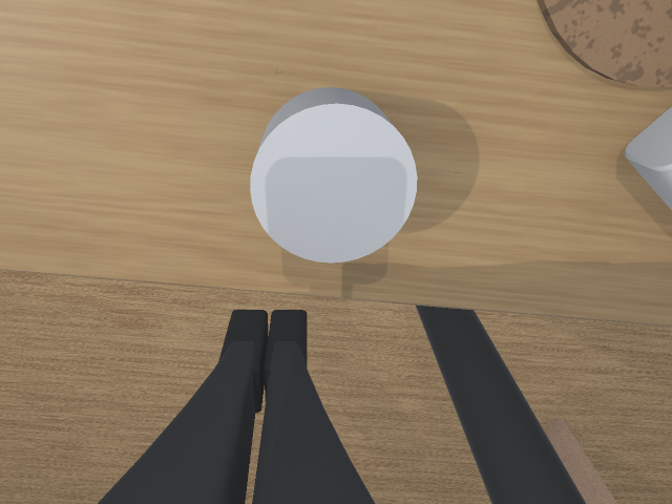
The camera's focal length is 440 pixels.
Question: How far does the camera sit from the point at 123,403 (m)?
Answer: Seen from the camera, the point at 123,403 lies at a depth of 1.382 m.

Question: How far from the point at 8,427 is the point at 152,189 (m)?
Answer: As the crow flies, the point at 152,189 to the point at 8,427 is 1.746 m.

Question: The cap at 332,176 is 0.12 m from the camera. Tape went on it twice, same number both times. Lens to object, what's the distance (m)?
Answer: The depth of the cap at 332,176 is 0.12 m.

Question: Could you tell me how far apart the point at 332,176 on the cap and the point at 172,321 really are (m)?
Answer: The distance from the point at 332,176 on the cap to the point at 172,321 is 1.287 m.

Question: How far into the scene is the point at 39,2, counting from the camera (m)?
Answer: The range from the camera to the point at 39,2 is 0.121 m.

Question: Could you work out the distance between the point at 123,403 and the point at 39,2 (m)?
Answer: Measured point to point, the point at 123,403 and the point at 39,2 are 1.567 m apart.

